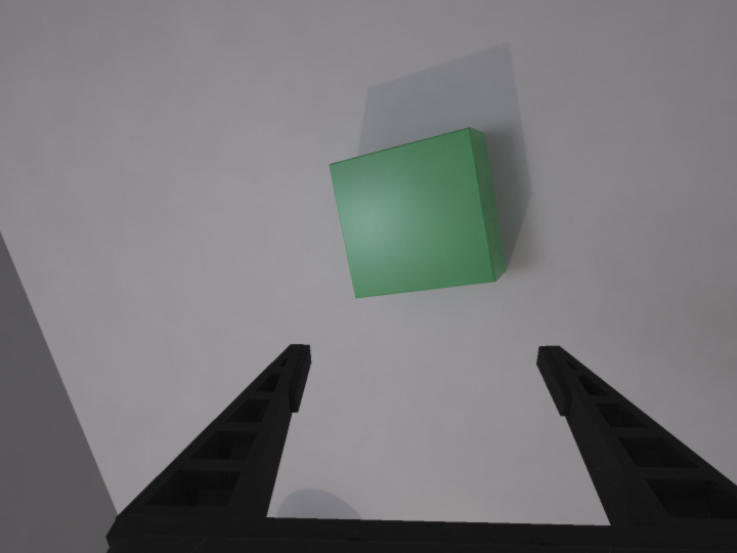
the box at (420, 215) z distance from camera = 265 mm
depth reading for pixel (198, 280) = 388 mm
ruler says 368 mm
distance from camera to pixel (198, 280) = 368 mm
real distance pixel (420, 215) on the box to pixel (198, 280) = 196 mm
